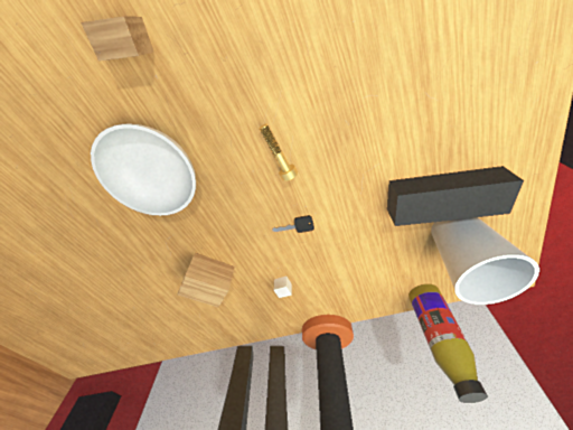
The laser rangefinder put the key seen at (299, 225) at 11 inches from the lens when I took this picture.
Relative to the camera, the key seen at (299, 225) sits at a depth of 11 inches.
